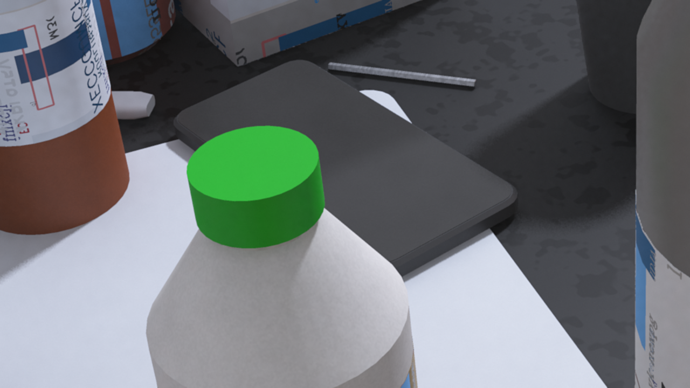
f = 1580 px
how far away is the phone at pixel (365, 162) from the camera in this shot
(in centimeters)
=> 59.4
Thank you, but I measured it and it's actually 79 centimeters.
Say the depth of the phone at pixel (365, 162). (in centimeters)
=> 79
